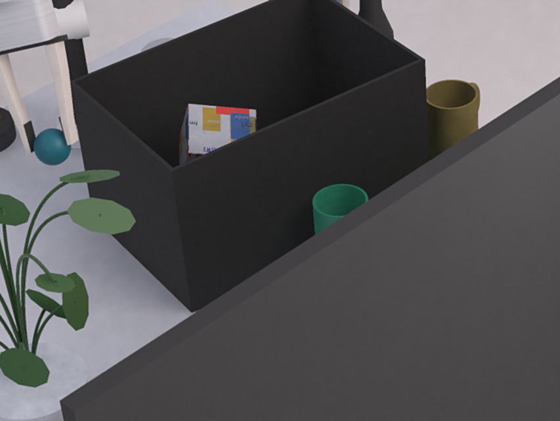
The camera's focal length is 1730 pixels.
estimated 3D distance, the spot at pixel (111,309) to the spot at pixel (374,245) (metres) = 0.71
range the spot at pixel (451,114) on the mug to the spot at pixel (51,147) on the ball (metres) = 0.62
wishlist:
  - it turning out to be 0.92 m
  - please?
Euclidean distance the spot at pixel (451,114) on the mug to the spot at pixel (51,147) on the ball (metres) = 0.62
